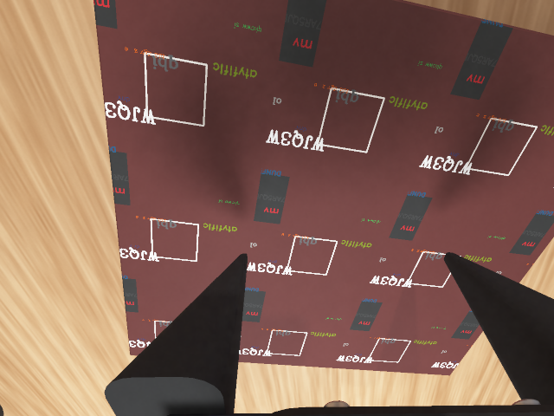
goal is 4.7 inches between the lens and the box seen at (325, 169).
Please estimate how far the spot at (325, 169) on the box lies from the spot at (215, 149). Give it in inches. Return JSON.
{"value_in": 1.7}
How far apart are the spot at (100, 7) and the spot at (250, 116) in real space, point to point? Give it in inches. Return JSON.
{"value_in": 2.1}
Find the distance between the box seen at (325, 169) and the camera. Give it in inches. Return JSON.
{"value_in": 4.4}
